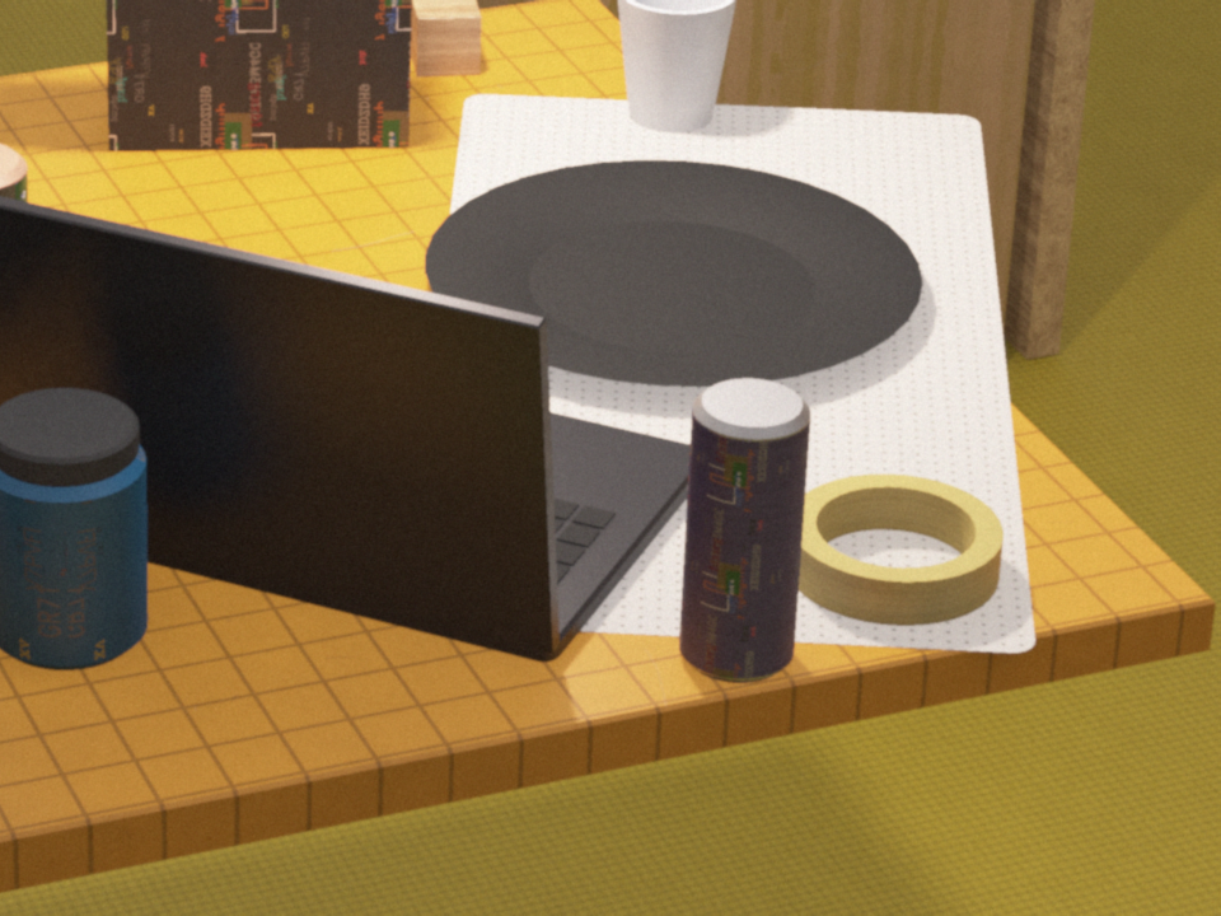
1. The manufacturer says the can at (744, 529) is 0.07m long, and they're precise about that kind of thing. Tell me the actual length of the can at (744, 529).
It's 0.07m, as stated.
